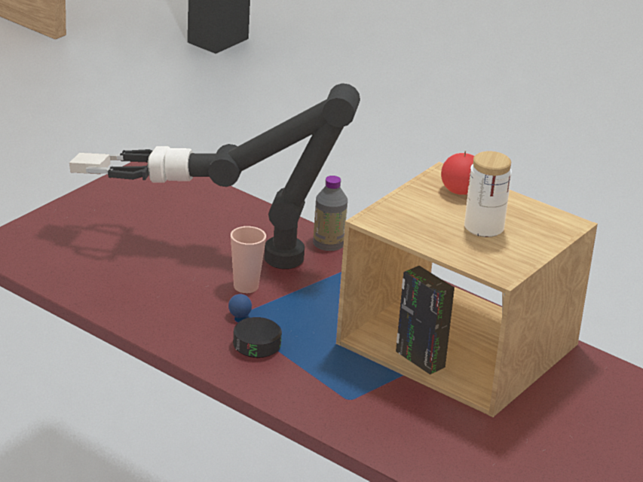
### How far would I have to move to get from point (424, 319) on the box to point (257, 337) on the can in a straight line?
0.3 m.

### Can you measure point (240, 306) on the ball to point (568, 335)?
0.59 m.

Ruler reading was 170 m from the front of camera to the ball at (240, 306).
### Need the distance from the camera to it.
Roughly 3.07 m. The 170 m figure must have the wrong number or unit.

